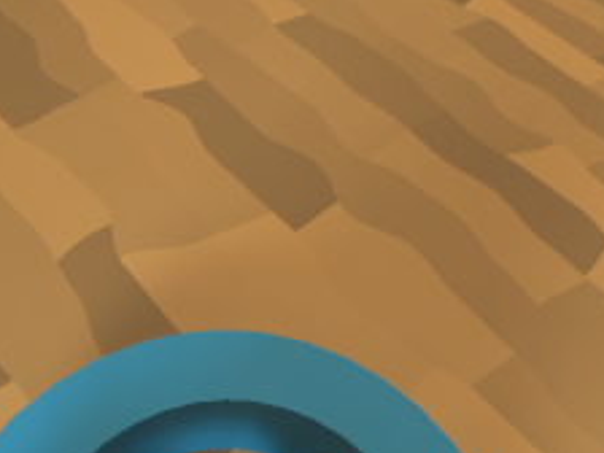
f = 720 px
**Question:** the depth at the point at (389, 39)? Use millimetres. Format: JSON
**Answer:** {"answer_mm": 301}

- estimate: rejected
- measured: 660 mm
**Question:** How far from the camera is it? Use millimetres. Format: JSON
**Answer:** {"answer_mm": 660}

